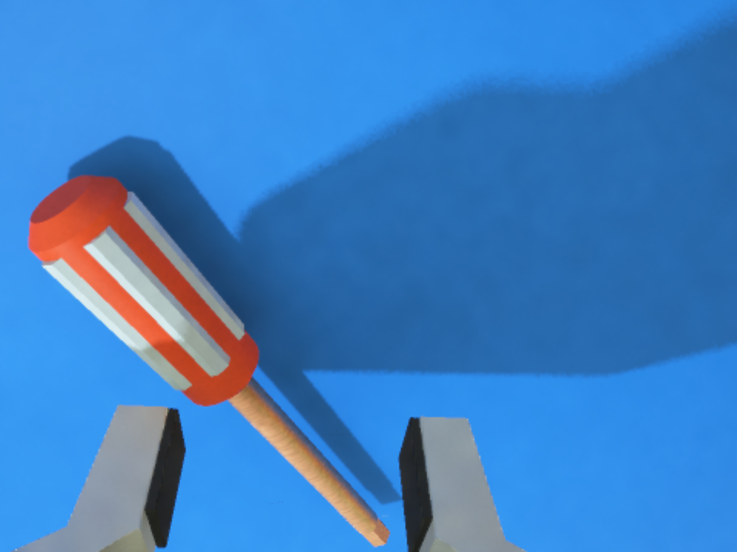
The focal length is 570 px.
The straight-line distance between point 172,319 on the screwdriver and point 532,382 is 8.7 cm.
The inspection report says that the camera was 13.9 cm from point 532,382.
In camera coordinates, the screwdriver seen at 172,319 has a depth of 9.3 cm.
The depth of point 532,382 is 13.9 cm.
